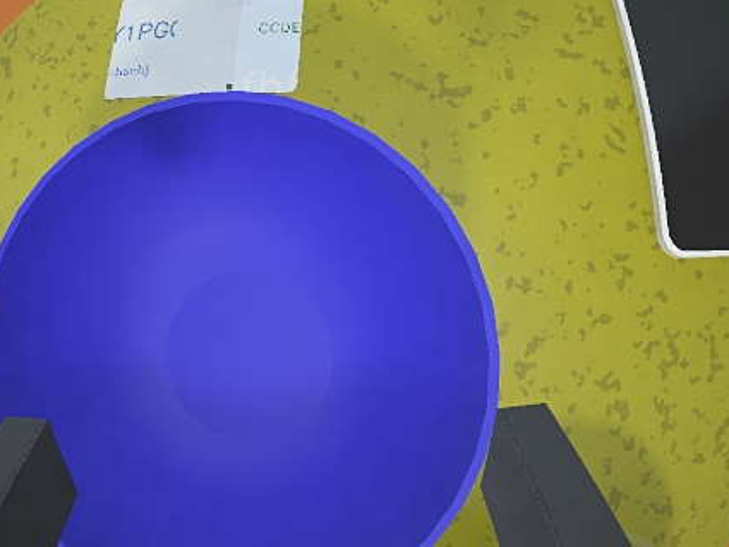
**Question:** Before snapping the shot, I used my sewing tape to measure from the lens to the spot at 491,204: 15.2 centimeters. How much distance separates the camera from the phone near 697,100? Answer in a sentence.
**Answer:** The camera is separated from the phone near 697,100 by 14.7 centimeters.

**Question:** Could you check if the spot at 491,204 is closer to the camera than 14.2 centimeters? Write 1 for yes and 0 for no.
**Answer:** 0

